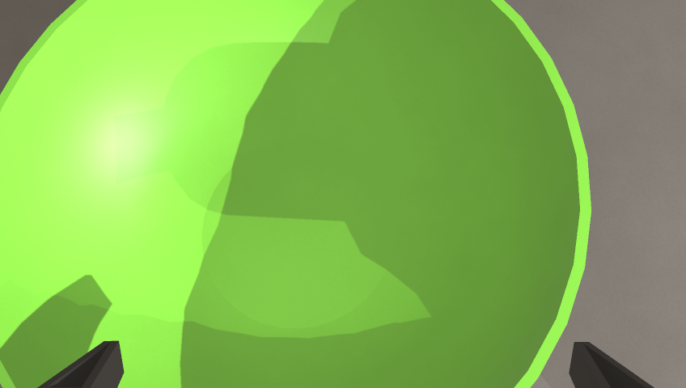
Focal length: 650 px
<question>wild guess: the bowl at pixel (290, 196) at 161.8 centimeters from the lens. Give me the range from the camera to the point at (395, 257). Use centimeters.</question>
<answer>23.8 centimeters</answer>
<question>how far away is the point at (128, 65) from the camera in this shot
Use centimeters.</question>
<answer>23.5 centimeters</answer>
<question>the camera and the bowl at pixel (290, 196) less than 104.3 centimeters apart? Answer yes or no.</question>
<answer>yes</answer>
